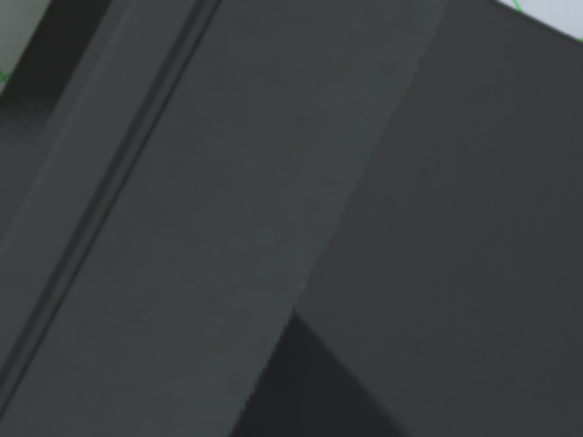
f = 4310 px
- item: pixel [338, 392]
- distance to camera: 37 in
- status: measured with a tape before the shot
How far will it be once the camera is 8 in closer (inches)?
29 in
